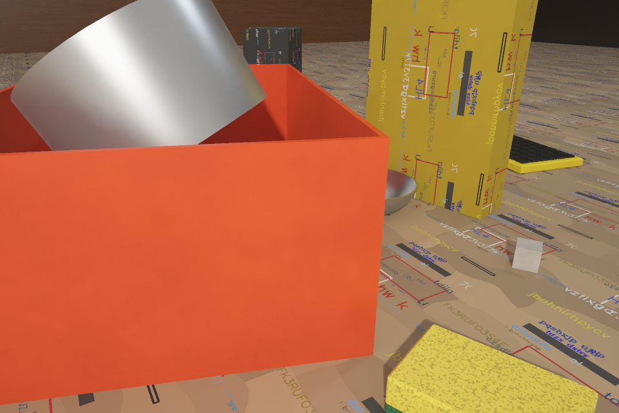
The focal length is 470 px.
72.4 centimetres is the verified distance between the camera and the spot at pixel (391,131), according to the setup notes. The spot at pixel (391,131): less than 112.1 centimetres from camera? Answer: Yes
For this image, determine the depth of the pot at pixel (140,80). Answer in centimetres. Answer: 33.8 centimetres
